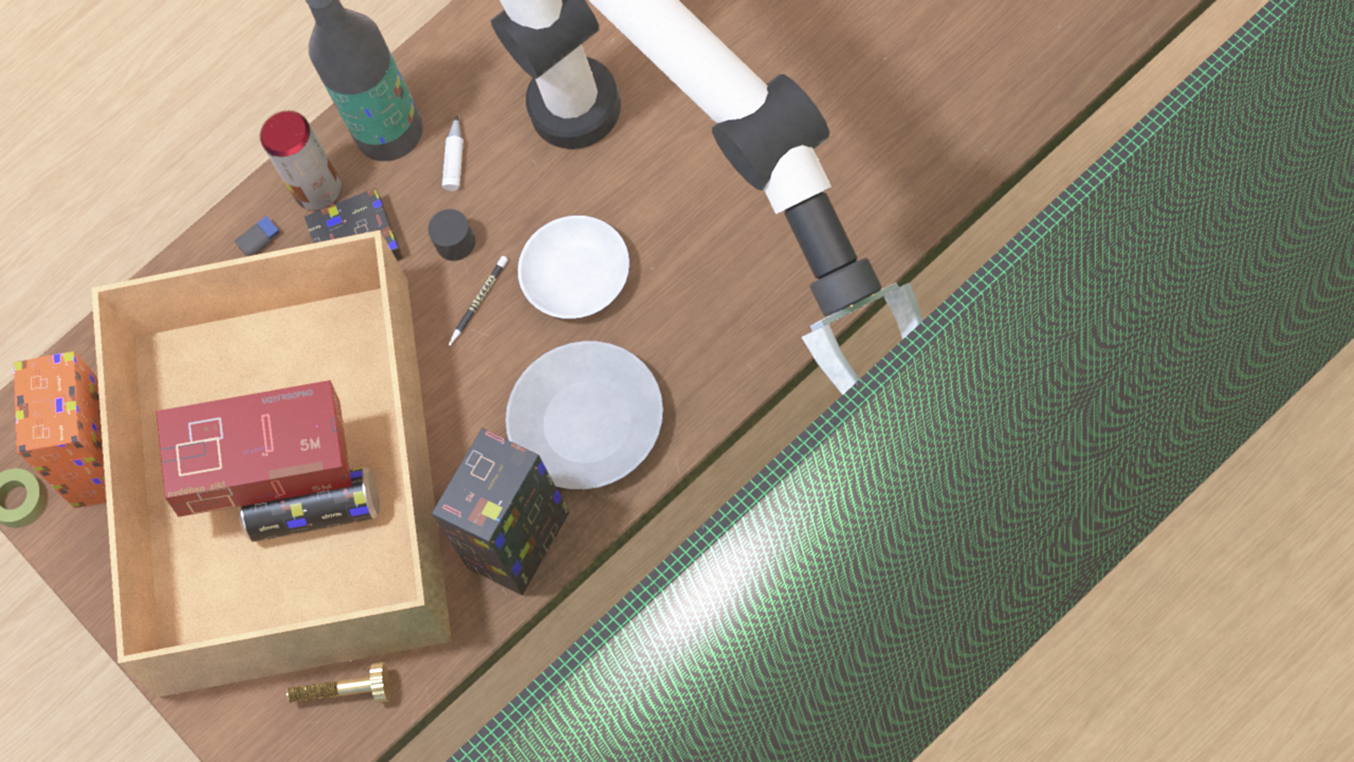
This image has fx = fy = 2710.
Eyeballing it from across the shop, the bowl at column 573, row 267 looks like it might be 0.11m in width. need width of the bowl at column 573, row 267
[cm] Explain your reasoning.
Depth ≈ 279.2 cm
Edge pixels: (518, 267), (627, 267)
Size in pixels = 627 - 518 = 109 px
Real size = depth · size in pixels / focal length = 279.2 · 109 / 2710 = 11.2 cm
